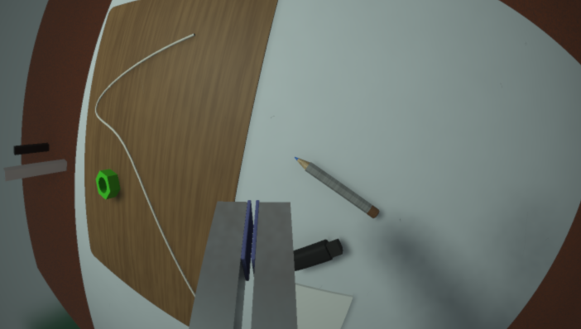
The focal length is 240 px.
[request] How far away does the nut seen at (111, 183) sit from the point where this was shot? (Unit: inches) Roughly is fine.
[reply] 11
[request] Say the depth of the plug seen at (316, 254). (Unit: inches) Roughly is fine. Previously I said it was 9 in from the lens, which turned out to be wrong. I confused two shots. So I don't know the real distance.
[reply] 8
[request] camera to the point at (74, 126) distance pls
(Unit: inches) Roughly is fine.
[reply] 60
